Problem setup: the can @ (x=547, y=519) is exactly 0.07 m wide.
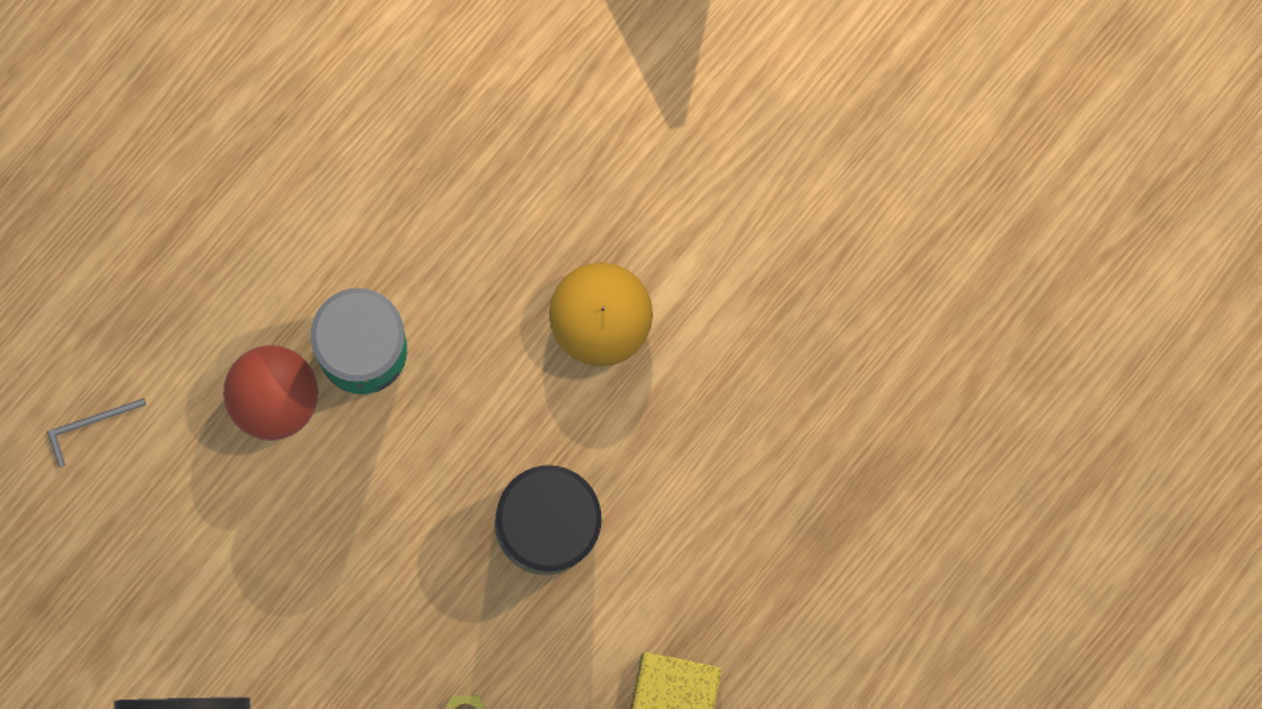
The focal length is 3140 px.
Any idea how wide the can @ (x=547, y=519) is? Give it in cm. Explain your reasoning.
True size = 7.0 cm, as given
There's nothing to calculate: the width is 7.0 cm.
